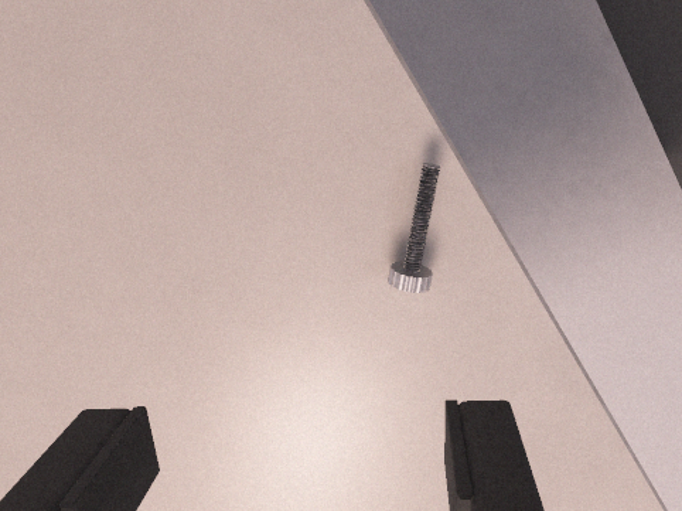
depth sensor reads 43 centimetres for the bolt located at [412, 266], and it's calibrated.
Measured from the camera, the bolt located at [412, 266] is 43 centimetres away.
